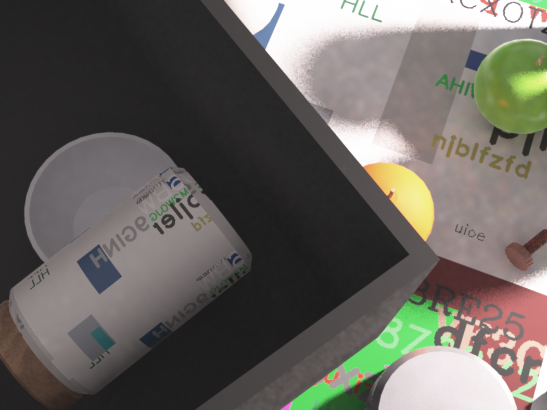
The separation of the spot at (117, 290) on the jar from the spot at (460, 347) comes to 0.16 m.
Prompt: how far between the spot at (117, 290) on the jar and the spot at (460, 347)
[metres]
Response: 0.16

